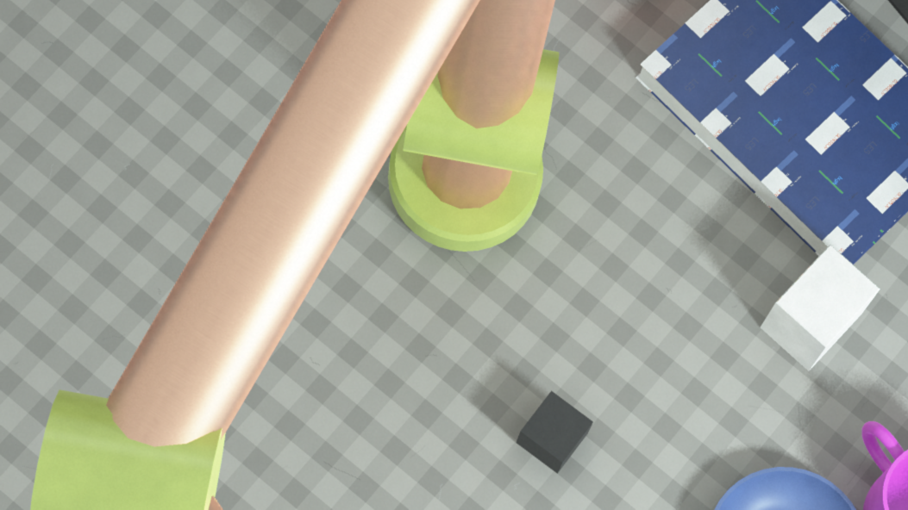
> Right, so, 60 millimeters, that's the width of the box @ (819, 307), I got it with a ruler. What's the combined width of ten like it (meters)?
0.6 m.
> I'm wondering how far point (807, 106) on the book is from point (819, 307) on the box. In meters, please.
0.21 m.
